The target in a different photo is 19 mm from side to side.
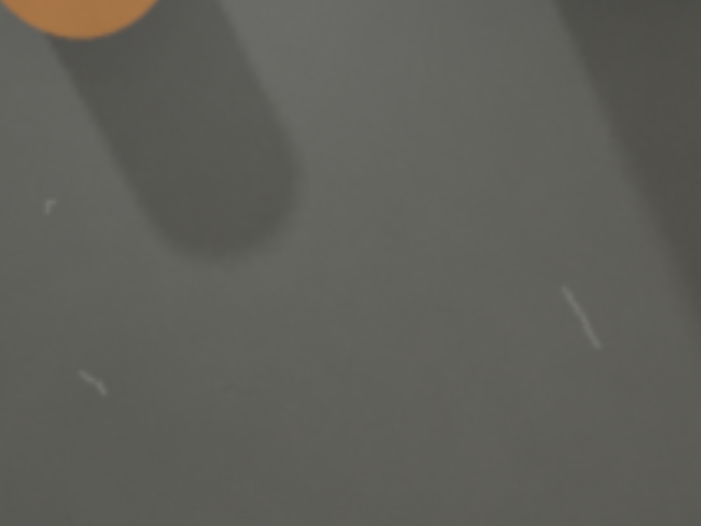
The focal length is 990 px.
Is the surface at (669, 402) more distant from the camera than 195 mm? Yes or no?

Yes

